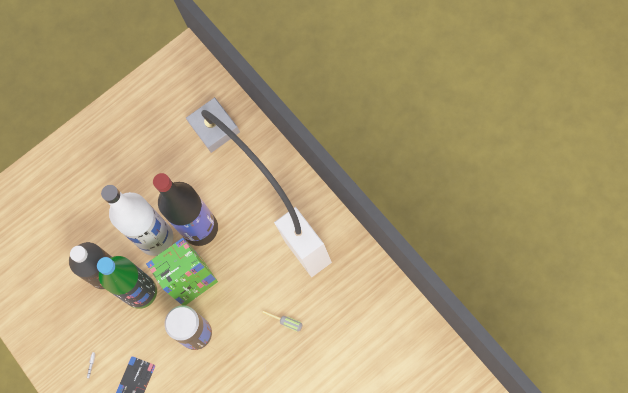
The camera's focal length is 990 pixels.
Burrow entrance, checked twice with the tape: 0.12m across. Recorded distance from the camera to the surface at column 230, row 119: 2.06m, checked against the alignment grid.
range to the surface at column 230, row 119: 2.06m
